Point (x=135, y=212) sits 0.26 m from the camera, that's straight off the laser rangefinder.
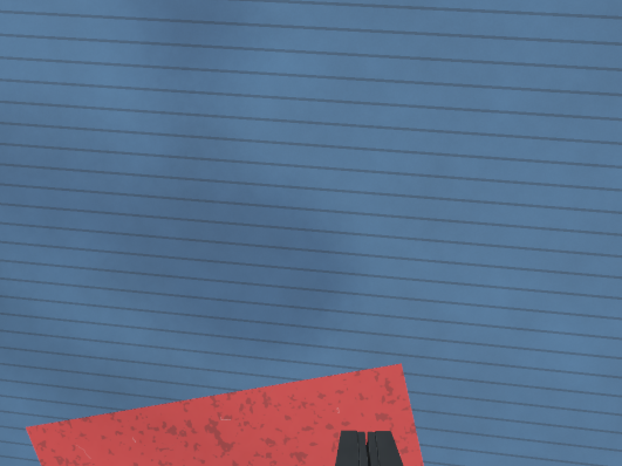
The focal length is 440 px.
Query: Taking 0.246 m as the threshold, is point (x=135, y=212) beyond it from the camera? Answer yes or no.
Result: yes
